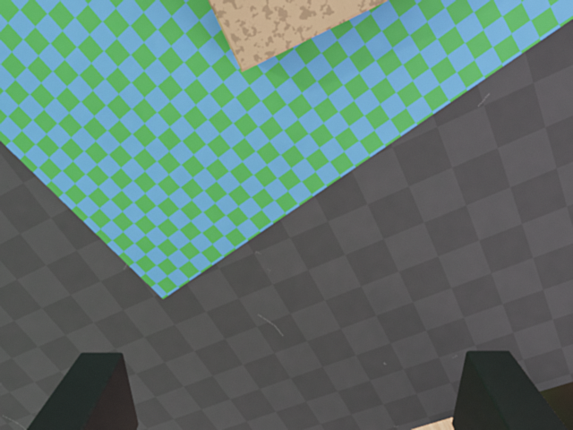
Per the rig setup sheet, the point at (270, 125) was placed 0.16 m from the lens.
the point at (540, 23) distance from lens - 0.142 m
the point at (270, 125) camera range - 0.16 m
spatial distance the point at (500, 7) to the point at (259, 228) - 0.117 m
